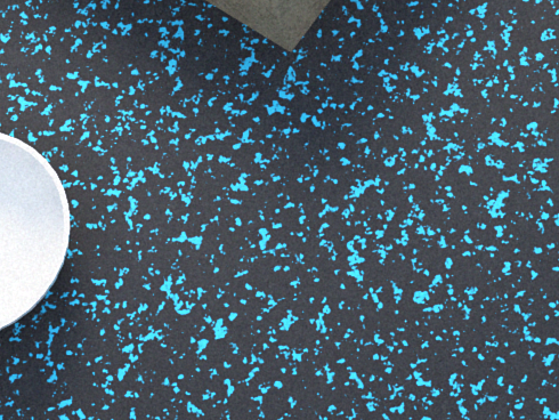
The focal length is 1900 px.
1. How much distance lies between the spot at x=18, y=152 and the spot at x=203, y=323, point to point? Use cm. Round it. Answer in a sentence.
I'd say 15 cm.
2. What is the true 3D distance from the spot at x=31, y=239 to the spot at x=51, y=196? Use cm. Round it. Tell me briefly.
Estimated: 3 cm.
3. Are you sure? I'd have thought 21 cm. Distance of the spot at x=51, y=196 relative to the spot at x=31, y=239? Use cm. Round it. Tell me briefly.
Somewhere around 3 cm.
